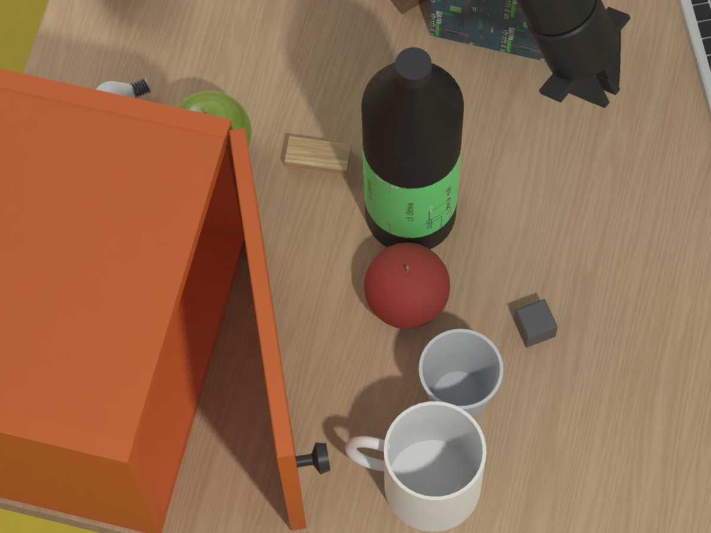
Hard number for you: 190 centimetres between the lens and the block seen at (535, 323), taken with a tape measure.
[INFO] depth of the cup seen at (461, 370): 191 centimetres.
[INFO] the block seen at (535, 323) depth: 190 centimetres.
